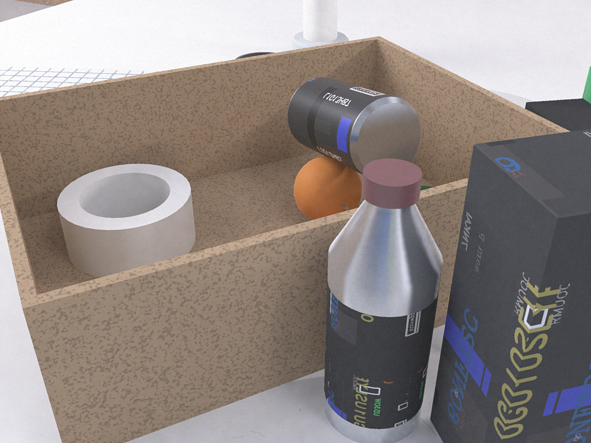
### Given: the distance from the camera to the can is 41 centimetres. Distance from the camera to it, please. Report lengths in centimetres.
41 centimetres

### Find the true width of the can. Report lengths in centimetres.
around 5.2 centimetres

